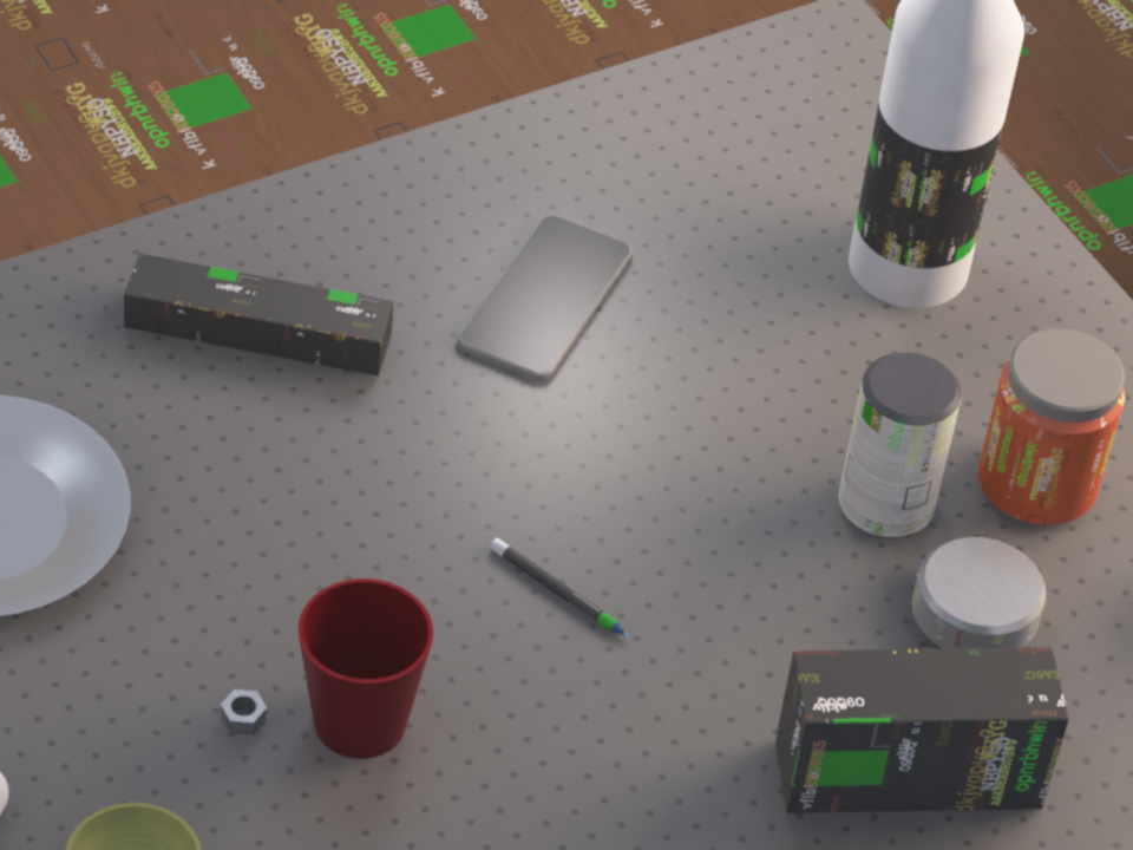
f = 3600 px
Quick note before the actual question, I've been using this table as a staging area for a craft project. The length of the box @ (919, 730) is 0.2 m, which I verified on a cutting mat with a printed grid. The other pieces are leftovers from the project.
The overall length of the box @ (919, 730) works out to 0.2 m.
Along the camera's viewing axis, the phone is 2.9 m out.
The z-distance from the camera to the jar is 2.6 m.
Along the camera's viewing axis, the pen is 2.6 m out.
